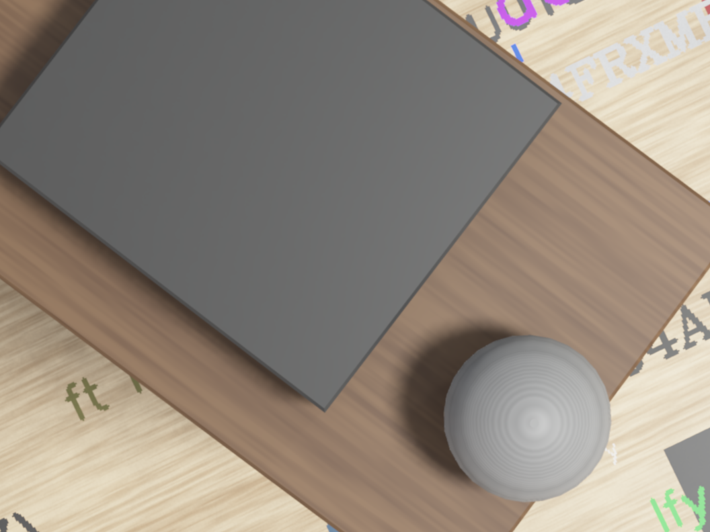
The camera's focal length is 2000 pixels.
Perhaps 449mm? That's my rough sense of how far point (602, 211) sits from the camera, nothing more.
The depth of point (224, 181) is 472mm.
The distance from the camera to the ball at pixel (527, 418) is 457mm.
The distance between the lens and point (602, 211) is 497mm.
